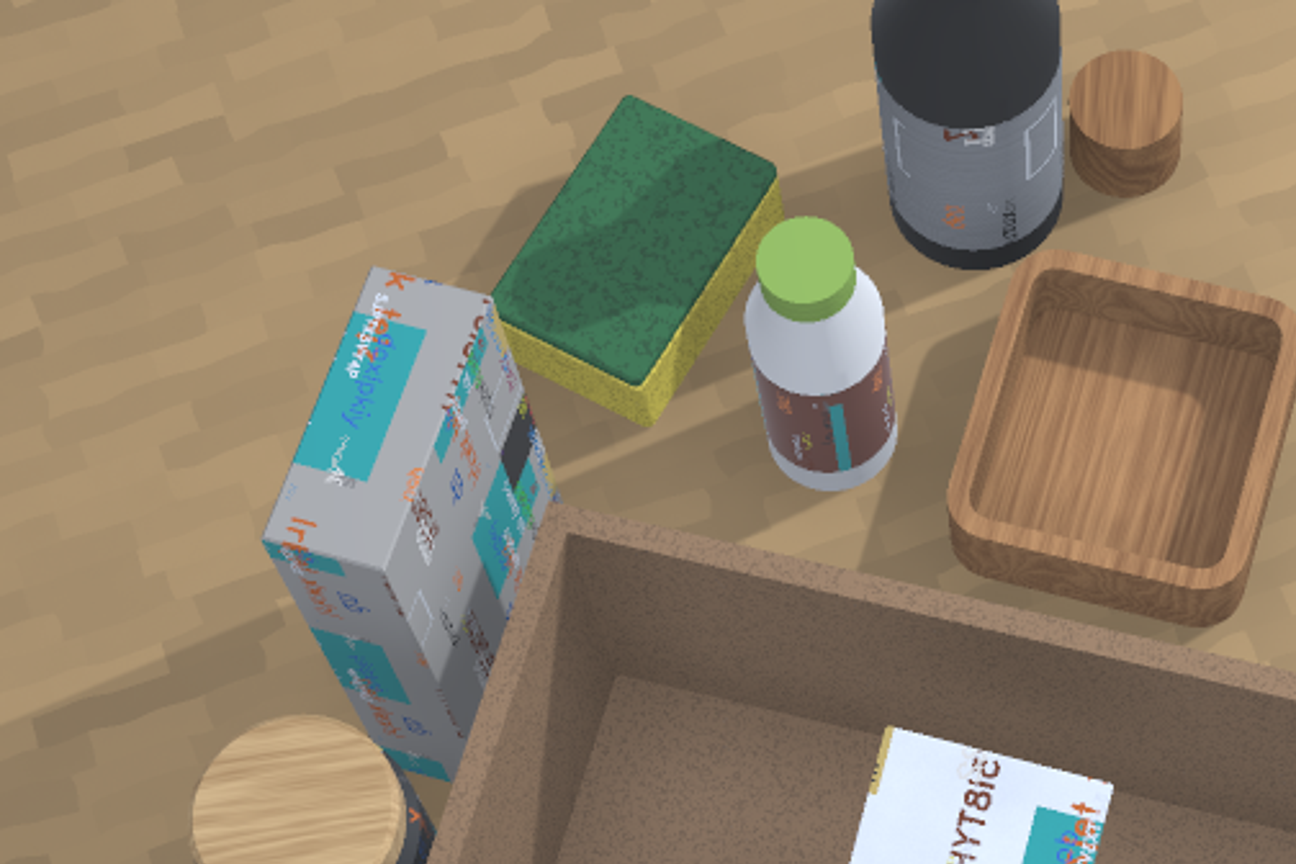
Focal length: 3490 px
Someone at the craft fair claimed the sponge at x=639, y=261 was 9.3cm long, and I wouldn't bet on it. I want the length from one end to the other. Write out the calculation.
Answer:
Depth ≈ 117.8 cm
Edge pixels: (557, 382), (716, 136)
Apparent size = √((716 − 557)² + (382 − 136)²) = 293 px
Actual size = depth × apparent size / focal length = 117.8 × 293 / 3490 = 9.9 cm
